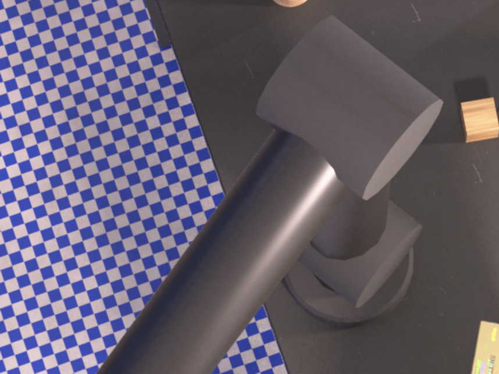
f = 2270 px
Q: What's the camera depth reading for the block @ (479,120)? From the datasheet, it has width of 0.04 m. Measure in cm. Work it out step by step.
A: Physical size = 4.0 cm (as stated)
Edge pixels: (462, 123), (497, 116)
Size in pixels = √((497 − 462)² + (123 − 116)²) = 36 px
Depth = focal length × physical size ÷ size in pixels = 2270 × 4.0 ÷ 36 = 252.2 cm
